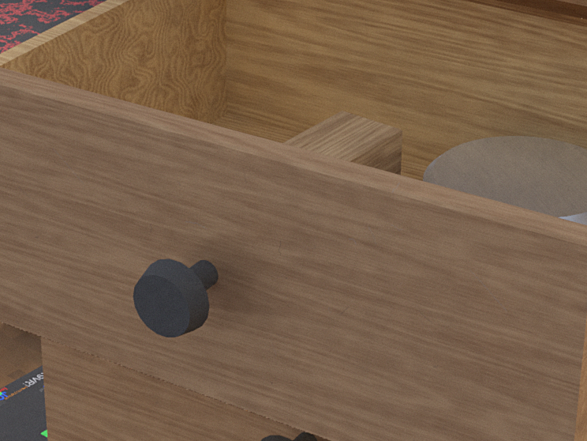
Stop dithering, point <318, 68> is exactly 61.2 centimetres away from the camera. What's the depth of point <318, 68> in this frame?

61.2 centimetres

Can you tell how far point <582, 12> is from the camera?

around 69.7 centimetres

